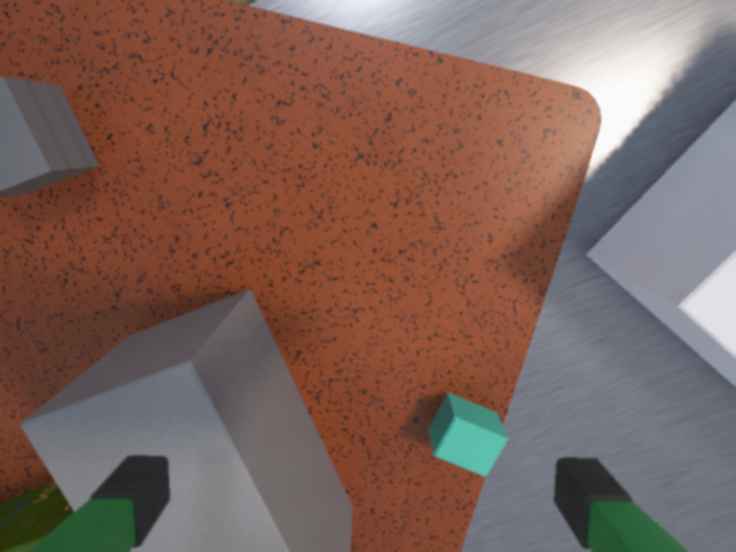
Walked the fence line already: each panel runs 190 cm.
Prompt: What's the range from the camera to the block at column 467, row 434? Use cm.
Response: 20.9 cm

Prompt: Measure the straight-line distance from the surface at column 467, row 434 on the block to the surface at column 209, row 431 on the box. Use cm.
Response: 10.5 cm

